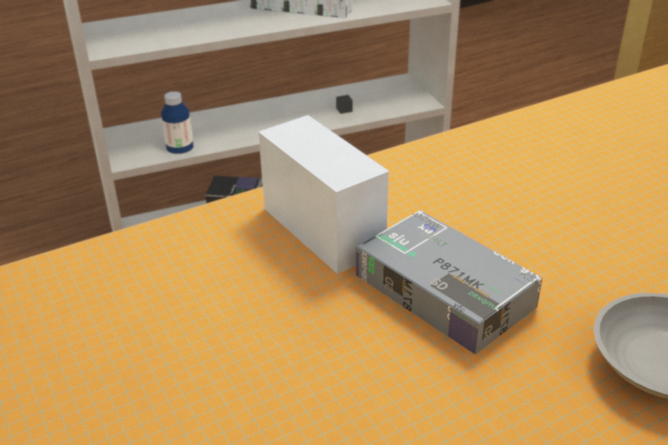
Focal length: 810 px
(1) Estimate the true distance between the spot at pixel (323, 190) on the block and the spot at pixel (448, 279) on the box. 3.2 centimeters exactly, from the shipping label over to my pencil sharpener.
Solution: About 9 centimeters
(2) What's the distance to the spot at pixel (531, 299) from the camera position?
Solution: About 47 centimeters
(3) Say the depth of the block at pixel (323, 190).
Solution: About 48 centimeters
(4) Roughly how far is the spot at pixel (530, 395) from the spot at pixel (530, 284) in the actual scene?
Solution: About 7 centimeters
